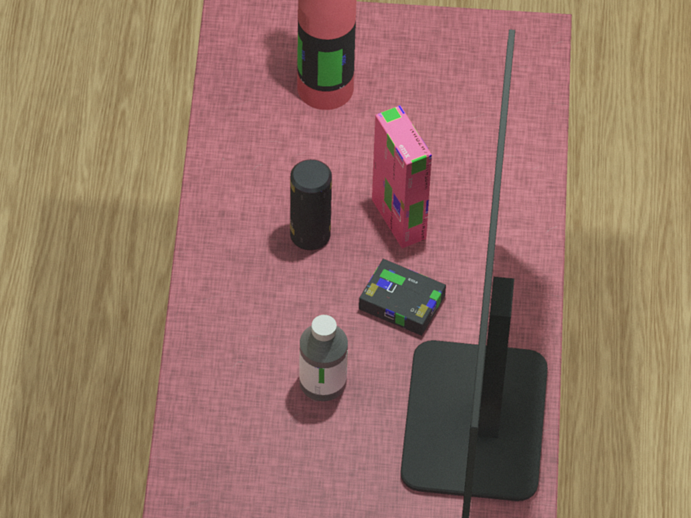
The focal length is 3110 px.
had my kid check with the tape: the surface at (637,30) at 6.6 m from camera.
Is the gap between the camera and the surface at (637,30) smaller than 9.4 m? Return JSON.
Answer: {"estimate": true}
